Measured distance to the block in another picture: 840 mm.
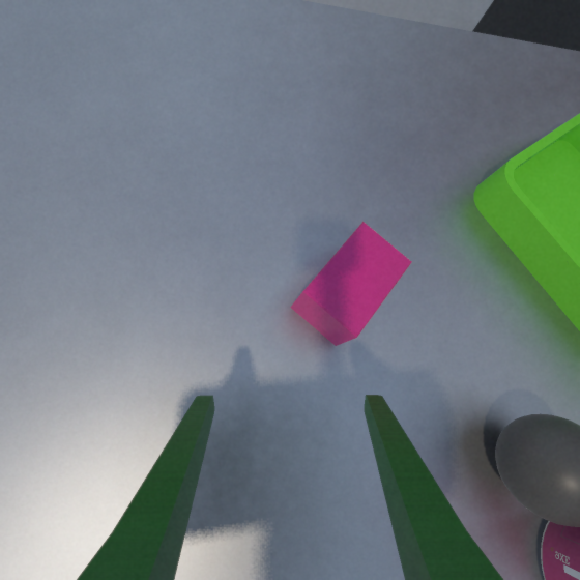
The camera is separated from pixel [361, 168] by 261 mm.
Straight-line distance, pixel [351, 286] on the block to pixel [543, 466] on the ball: 136 mm.
